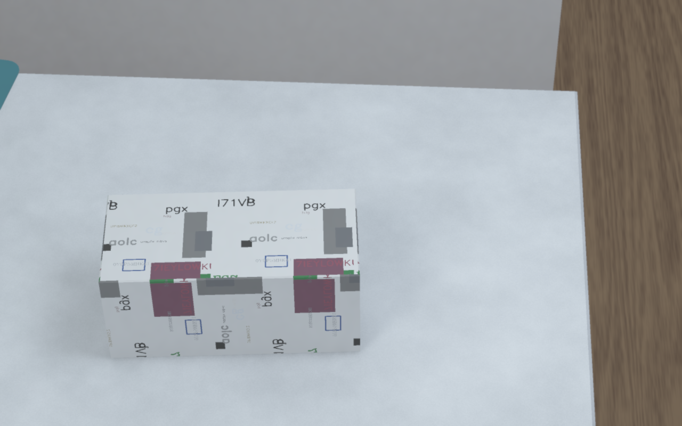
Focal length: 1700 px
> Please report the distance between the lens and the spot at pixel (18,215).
1062 mm
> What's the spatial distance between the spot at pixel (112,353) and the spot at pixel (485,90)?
326 mm
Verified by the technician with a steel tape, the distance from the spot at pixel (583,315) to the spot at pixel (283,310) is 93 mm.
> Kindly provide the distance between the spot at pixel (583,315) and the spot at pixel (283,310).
93 mm
